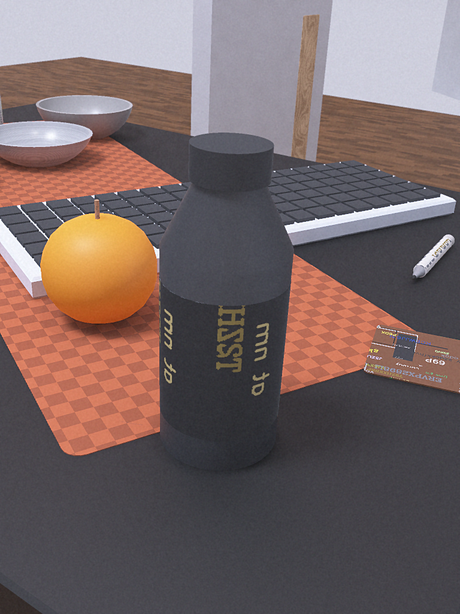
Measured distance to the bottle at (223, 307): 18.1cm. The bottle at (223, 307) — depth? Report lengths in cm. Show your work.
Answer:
Distance ≈ 18.1 cm (from the question)
There's nothing to calculate: the depth is 18.1 cm.
